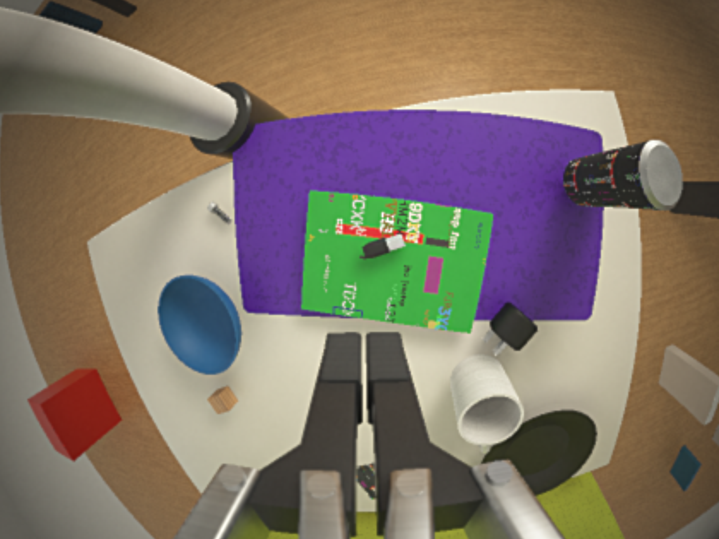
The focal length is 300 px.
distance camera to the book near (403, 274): 298 millimetres.
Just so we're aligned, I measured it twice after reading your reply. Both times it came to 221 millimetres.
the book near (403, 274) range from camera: 221 millimetres.
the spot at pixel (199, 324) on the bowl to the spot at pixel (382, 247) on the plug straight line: 198 millimetres.
